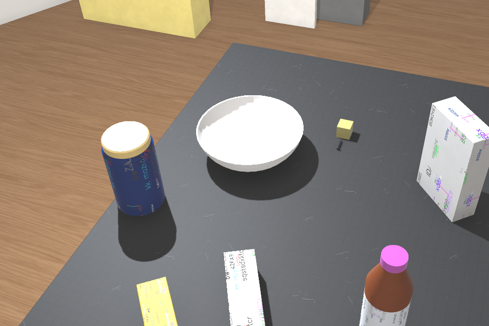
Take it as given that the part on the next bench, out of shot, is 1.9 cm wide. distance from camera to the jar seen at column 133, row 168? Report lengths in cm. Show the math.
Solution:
Real span ~ 7.7 cm
Endpoints: (108, 175), (157, 161)
Apparent span = sqrt((157 - 108)**2 + (175 - 161)**2) = 51 px
Focal length ~ 600 px
Distance from the camera = focal length * real span / apparent span = 600 * 7.7 / 51 = 90.6 cm
